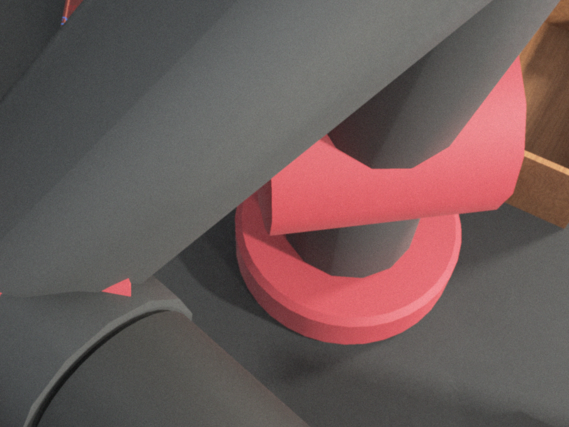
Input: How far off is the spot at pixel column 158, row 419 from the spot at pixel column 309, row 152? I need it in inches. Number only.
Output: 5.6
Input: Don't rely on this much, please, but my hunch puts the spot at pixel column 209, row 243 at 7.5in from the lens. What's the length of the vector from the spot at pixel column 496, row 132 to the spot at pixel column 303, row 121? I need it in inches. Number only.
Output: 6.3
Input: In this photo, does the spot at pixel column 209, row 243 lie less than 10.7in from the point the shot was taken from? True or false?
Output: False
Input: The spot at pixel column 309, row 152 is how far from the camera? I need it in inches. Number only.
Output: 13.2
